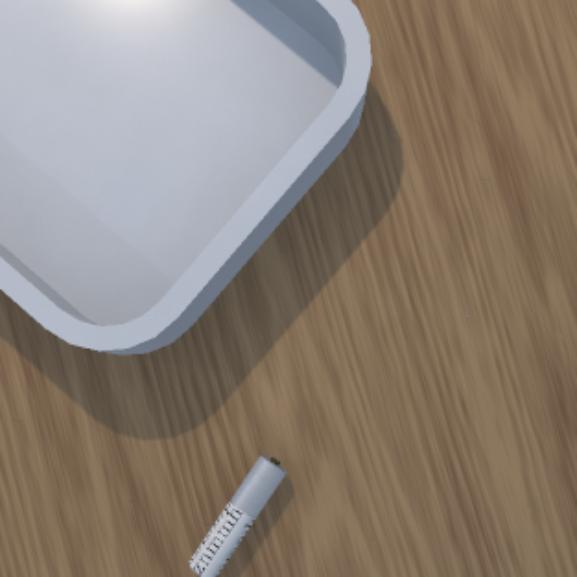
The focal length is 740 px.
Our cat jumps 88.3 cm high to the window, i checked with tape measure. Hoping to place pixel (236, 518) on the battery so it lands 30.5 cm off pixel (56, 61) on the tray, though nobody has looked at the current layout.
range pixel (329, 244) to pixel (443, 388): 6.3 cm
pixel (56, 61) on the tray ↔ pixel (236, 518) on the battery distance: 17.1 cm
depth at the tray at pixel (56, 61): 26.6 cm
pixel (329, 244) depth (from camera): 25.8 cm
